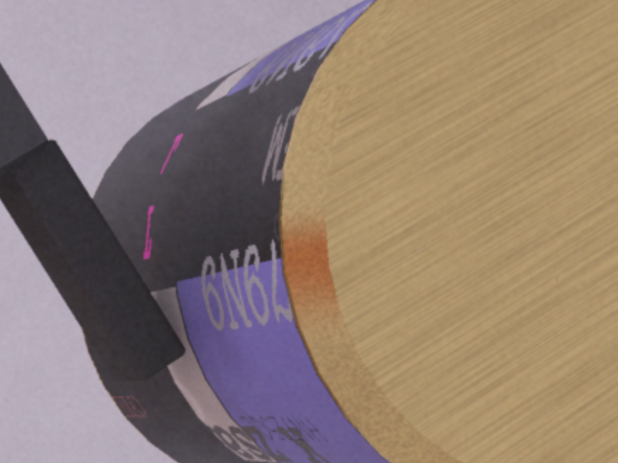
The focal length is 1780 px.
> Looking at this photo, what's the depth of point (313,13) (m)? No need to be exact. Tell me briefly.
Point (313,13) sits 0.68 meters from the camera.
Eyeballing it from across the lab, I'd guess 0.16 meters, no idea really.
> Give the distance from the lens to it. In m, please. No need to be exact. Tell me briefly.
Relative to the camera, point (313,13) sits at a depth of 0.68 meters.
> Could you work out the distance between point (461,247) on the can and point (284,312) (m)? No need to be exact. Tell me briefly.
The direct distance between point (461,247) on the can and point (284,312) works out to 0.02 meters.
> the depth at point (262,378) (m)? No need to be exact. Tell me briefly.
Relative to the camera, point (262,378) sits at a depth of 0.23 meters.
